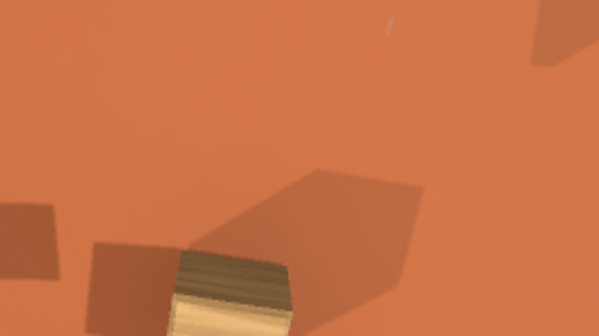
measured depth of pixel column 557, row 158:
19.9 centimetres.
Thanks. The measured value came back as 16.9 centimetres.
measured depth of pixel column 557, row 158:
16.9 centimetres.
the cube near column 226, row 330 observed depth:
14.8 centimetres.
